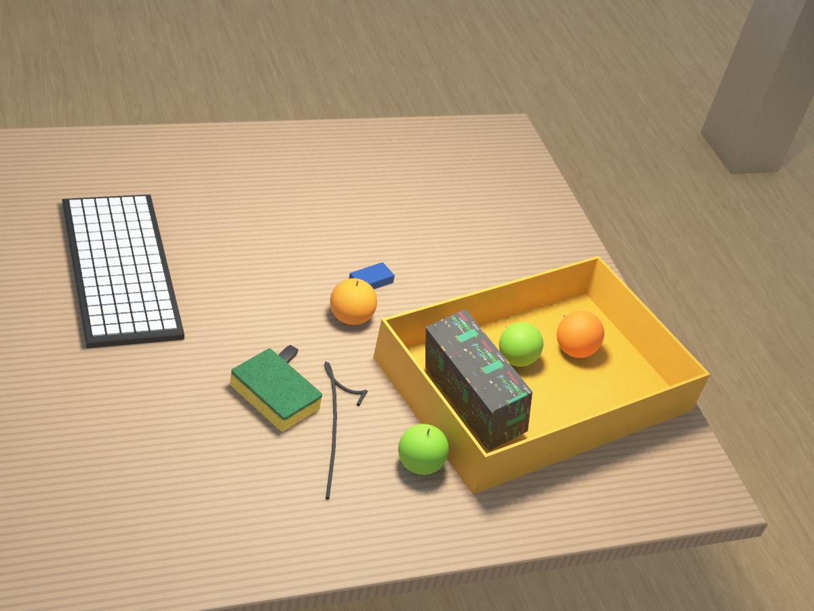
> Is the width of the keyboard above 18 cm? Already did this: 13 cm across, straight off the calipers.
No
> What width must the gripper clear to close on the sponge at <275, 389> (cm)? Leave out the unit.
8
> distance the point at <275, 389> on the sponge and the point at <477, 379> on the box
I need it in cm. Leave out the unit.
27
